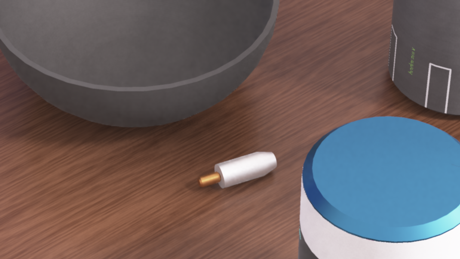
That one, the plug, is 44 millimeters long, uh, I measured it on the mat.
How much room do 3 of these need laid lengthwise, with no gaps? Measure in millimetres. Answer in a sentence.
Going by the figure you gave, it's 132 millimeters.
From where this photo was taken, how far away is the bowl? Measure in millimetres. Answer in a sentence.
The z-distance from the camera to the bowl is 1065 millimeters.
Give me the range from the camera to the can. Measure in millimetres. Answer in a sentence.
The depth of the can is 814 millimeters.
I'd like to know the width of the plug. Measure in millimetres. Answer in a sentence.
The physical width of the plug comes out to 13 millimeters.
